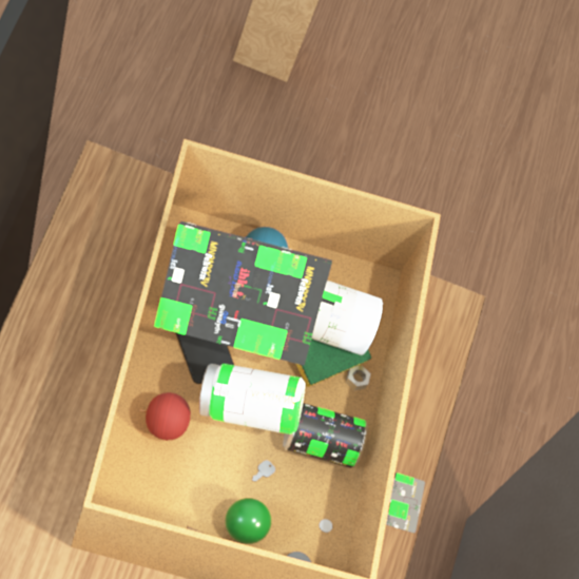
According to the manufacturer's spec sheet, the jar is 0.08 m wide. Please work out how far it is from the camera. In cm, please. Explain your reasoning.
Actual size = 8.0 cm (given)
Edges: (246, 425), (256, 370)
Size in the image = √((256 − 246)² + (425 − 370)²) = 56 px
Focal length ≈ 1480 px
Depth = focal length × actual size ÷ size in the image = 1480 × 8.0 ÷ 56 = 211.4 cm
